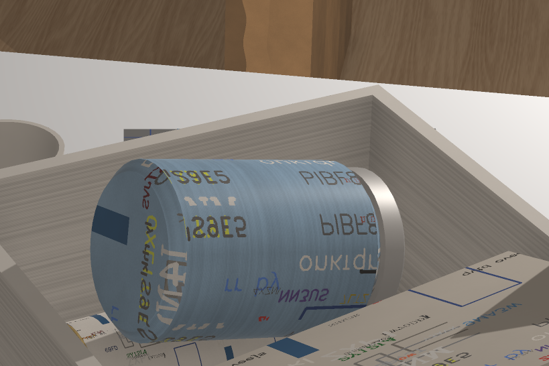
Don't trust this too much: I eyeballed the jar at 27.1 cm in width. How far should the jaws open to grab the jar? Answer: 8.5 cm.
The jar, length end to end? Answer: 15.1 cm.
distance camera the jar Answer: 104.1 cm.
